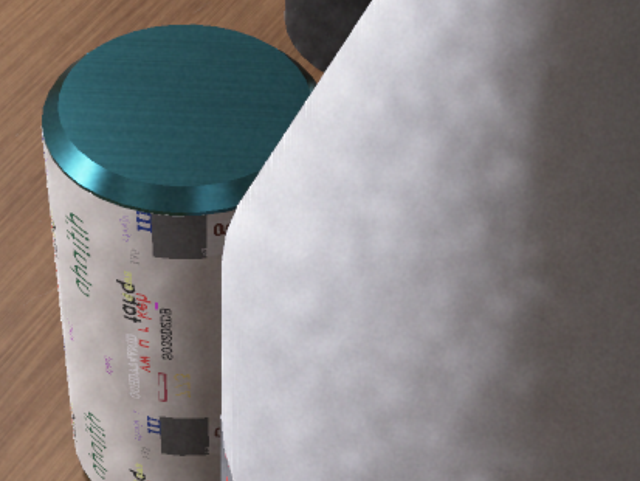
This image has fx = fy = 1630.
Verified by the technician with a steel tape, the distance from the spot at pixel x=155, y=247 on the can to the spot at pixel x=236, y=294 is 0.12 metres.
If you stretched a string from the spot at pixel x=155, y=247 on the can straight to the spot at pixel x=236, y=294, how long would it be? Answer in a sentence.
The segment joining the spot at pixel x=155, y=247 on the can and the spot at pixel x=236, y=294 has a length of 0.12 metres.

